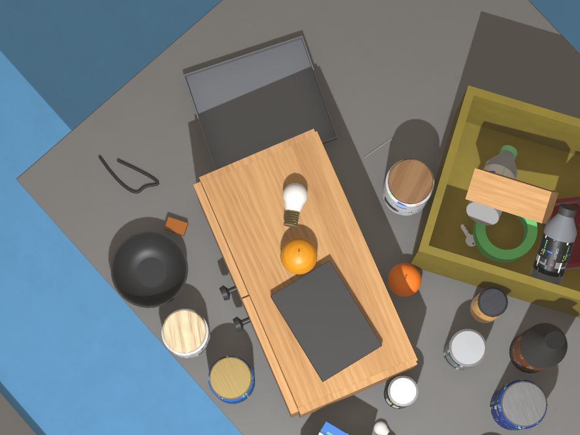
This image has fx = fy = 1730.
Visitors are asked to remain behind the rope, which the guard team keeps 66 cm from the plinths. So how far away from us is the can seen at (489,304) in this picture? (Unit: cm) Around 301 cm
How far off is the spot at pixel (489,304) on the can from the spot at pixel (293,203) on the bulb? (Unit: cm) Around 39 cm
